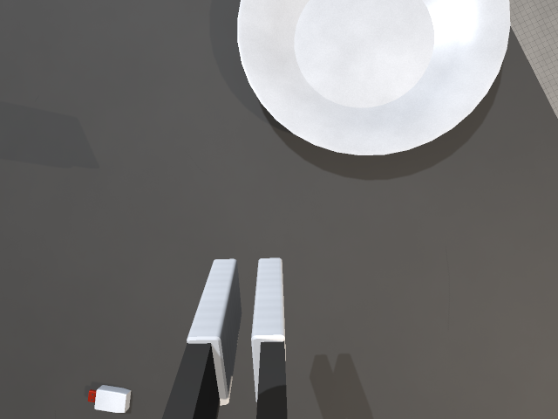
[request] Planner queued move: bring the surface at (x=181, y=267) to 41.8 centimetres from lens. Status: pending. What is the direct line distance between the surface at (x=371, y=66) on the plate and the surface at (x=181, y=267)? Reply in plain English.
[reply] Close to 19.5 centimetres.
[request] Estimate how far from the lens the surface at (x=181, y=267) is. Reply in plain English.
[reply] I'd estimate 21.1 centimetres.
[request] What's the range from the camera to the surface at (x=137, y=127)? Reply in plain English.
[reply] It's 21.7 centimetres away.
